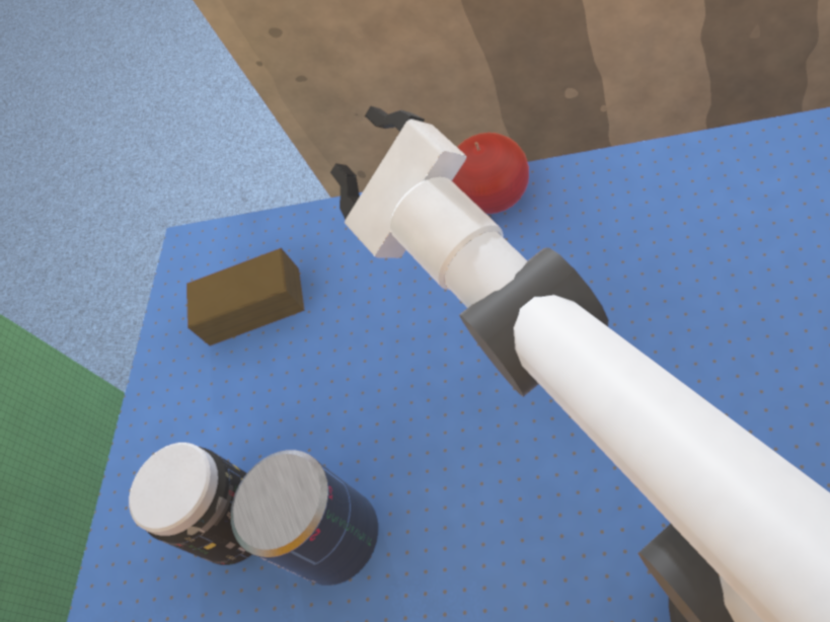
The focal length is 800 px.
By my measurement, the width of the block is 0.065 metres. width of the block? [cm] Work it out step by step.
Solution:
Real size ≈ 6.5 cm (from the question)
There's nothing to calculate: the width is 6.5 cm.
